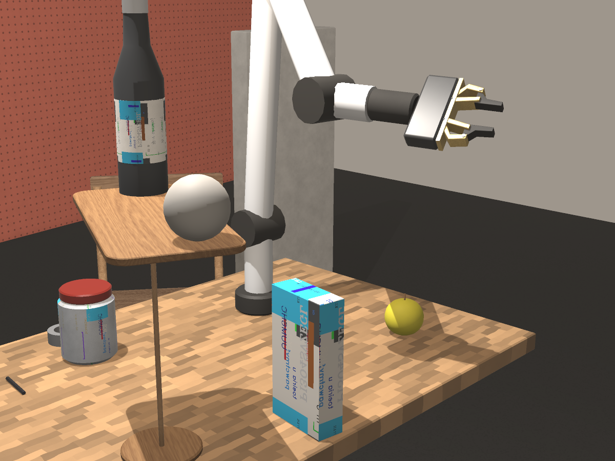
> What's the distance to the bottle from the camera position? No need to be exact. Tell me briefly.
About 103 cm from the camera.
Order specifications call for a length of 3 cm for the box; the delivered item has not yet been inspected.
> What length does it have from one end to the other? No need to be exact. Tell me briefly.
Maybe 19 cm.
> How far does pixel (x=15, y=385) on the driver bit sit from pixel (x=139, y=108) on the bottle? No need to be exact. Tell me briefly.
~45 cm
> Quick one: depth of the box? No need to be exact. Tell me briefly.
I'd say 106 cm.
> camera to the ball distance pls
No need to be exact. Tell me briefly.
The depth is 84 cm.
